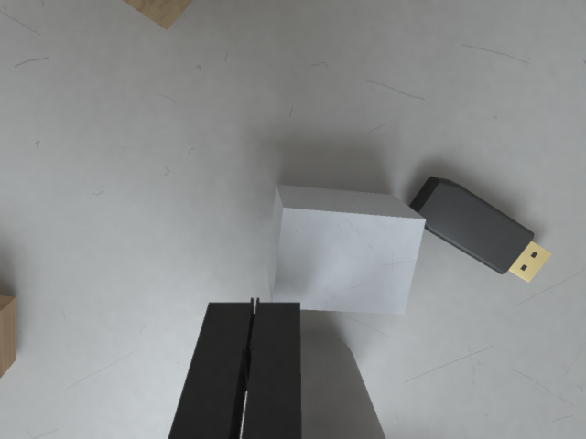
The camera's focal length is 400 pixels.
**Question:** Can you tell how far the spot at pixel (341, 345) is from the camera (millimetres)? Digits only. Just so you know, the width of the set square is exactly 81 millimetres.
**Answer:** 139

